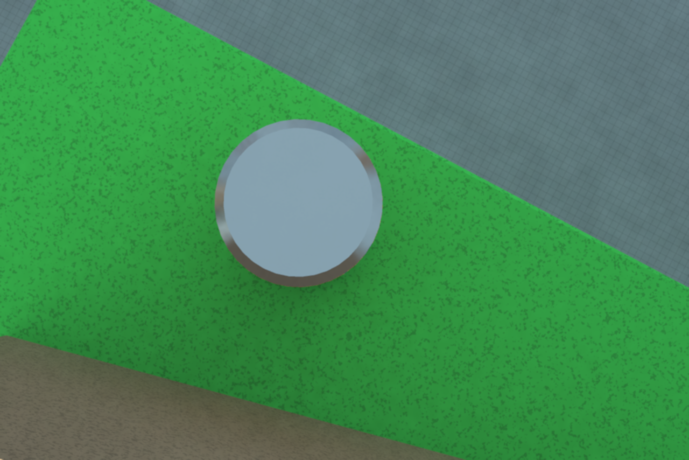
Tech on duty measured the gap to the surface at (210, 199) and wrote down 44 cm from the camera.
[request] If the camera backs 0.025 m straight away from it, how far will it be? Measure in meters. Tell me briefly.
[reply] That comes to 0.465 m.
